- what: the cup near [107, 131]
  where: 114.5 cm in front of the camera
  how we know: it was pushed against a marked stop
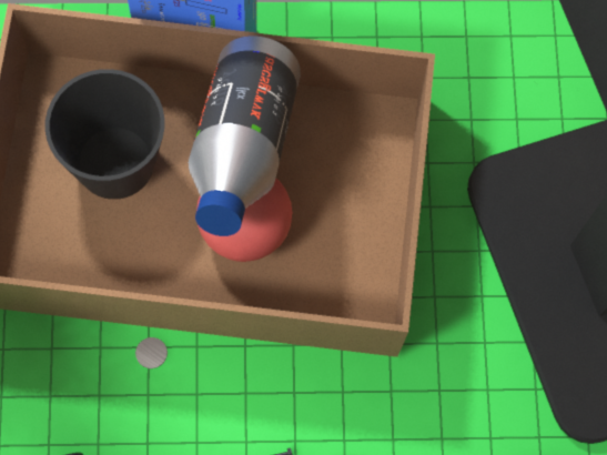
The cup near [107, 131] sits 114.5 cm from the camera.
